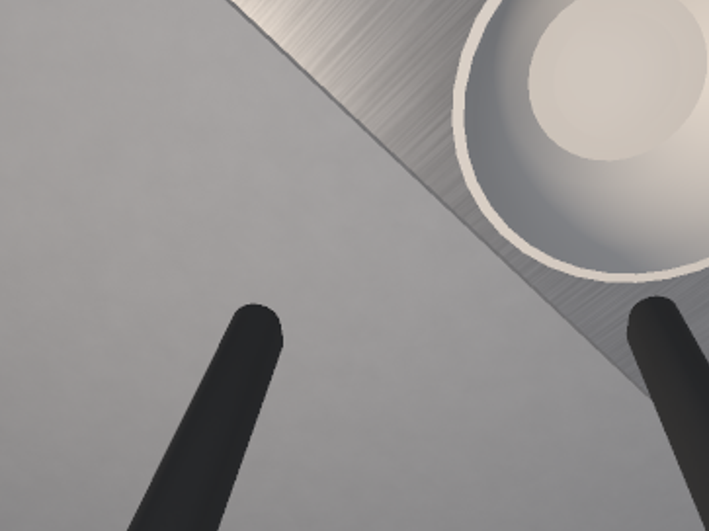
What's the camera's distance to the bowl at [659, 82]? 176mm
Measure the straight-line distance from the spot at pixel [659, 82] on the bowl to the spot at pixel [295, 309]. 1085mm
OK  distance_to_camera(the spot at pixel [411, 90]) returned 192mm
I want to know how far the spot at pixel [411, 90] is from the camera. 192mm
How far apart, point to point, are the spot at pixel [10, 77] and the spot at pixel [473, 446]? 1119mm
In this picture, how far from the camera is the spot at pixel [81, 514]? 1610mm
